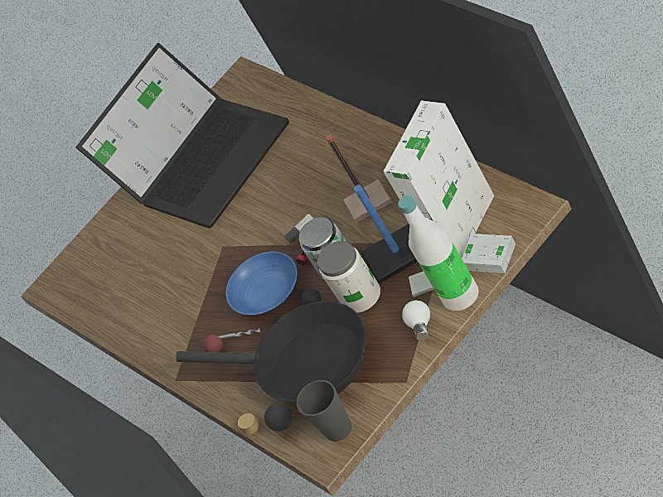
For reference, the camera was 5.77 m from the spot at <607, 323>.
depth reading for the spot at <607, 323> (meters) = 5.77
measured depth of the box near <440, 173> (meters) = 4.89
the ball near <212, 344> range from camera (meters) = 5.12
